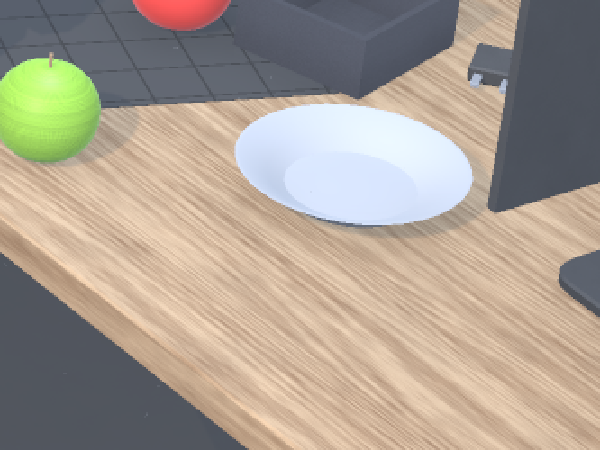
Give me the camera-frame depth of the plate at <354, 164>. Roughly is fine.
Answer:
8ft
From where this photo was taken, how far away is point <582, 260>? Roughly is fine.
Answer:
8ft
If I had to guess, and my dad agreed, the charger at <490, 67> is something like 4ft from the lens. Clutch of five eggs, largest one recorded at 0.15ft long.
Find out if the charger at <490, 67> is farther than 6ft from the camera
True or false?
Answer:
True
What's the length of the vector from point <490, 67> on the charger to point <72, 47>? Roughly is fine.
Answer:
1ft
